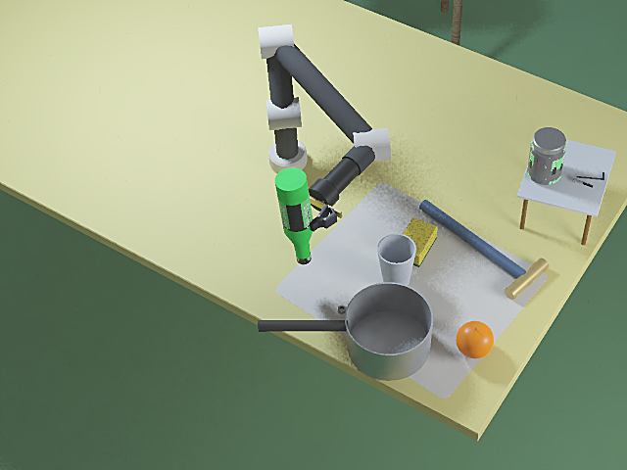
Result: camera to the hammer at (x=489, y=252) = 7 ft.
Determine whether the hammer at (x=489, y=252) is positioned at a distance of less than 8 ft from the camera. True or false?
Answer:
true
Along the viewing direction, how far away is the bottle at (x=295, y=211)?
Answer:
The camera is separated from the bottle at (x=295, y=211) by 6 ft.
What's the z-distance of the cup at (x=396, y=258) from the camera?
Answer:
The z-distance from the camera to the cup at (x=396, y=258) is 7 ft.
